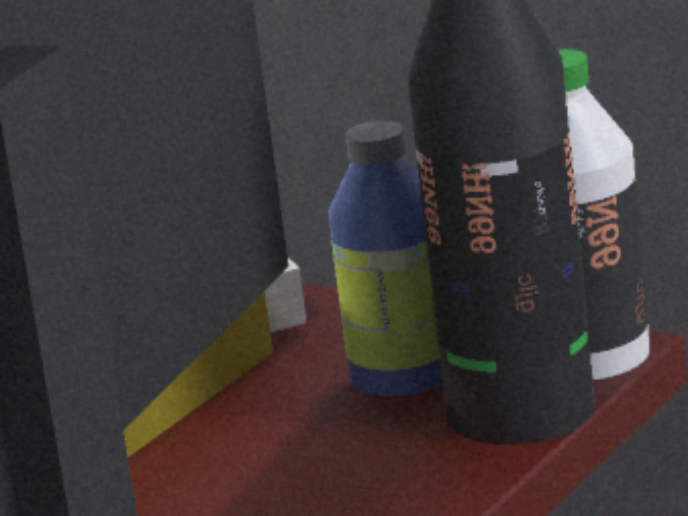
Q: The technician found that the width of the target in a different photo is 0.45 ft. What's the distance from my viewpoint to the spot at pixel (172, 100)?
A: The camera is separated from the spot at pixel (172, 100) by 4.3 ft.
